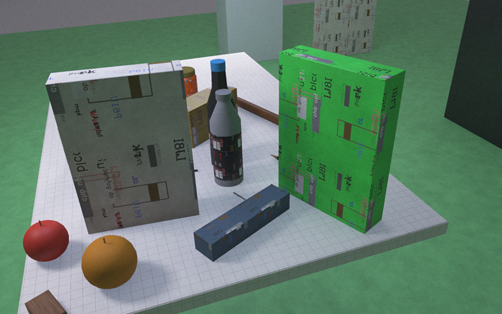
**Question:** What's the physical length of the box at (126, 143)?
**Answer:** It measures roughly 28.4 centimetres.

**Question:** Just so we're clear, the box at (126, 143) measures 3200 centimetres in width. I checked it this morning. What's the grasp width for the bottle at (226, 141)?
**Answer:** 5.8 centimetres, roughly.

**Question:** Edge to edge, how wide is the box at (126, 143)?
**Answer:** I think there's been a mix-up: it looks like 19.7 centimetres, not 3200 centimetres.

